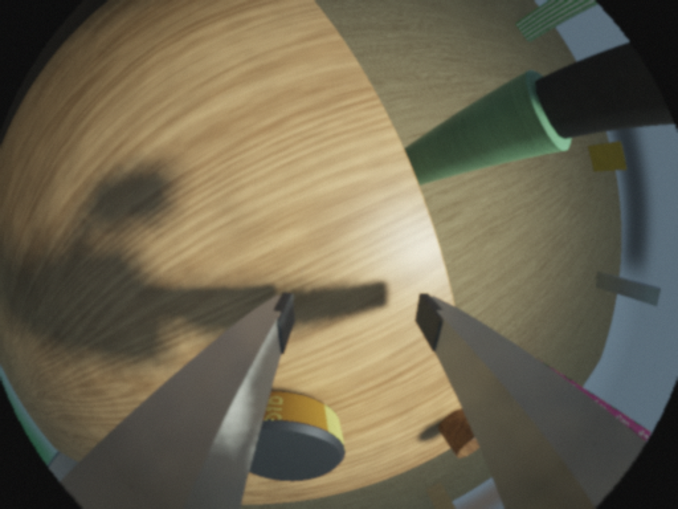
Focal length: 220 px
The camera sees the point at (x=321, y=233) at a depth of 5 inches.
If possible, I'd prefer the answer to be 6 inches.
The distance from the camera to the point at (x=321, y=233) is 5 inches.
